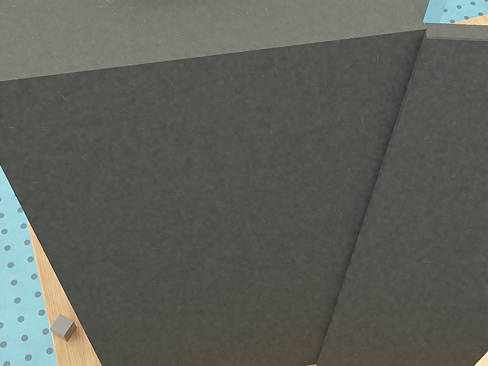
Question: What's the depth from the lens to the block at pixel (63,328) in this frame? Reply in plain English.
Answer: 106.6 cm, roughly.

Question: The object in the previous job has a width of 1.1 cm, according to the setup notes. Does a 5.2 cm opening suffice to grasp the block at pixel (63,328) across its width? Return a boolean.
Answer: True

